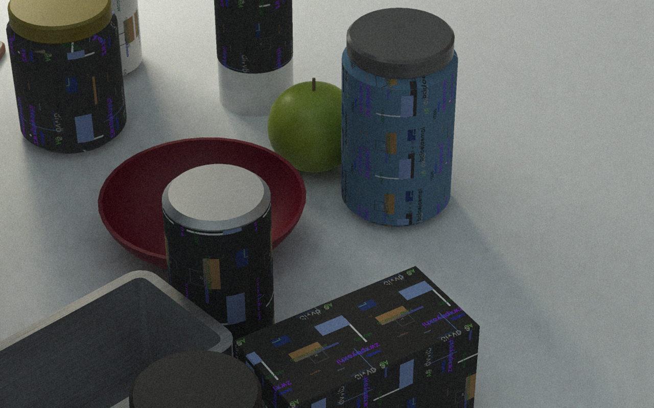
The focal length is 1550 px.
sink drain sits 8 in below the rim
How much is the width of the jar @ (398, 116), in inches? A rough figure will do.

3

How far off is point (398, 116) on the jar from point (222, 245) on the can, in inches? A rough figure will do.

7

